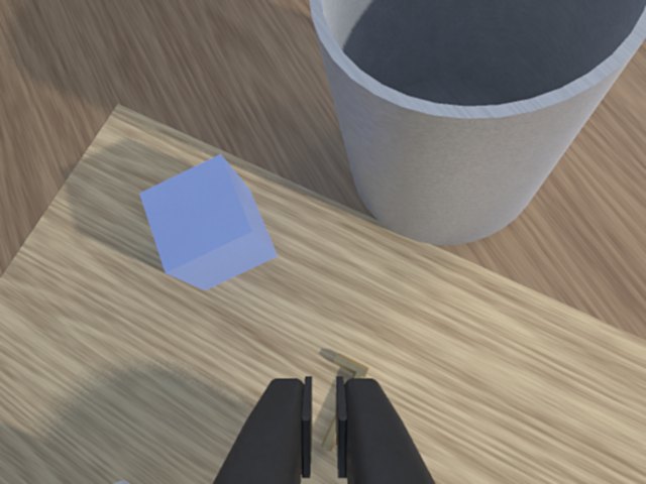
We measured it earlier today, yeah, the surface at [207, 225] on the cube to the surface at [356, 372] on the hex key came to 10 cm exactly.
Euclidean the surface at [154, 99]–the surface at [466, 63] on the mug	19.2 cm.
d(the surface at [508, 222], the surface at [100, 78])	27.4 cm.
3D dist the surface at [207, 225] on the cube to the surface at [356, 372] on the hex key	10 cm.
